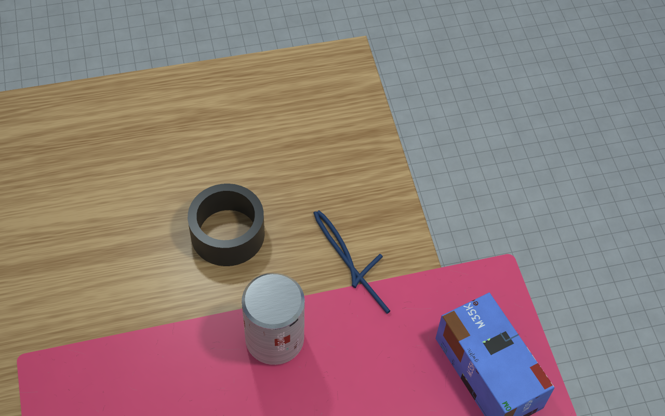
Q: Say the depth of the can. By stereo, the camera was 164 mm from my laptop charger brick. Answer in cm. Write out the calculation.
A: True size ≈ 7.1 cm
Edge pixels: (243, 319), (304, 319)
Size in the image = 304 - 243 = 61 px
Focal length ≈ 1030 px
Depth = focal length · true size / size in the image = 1030 · 7.1 / 61 = 119.9 cm
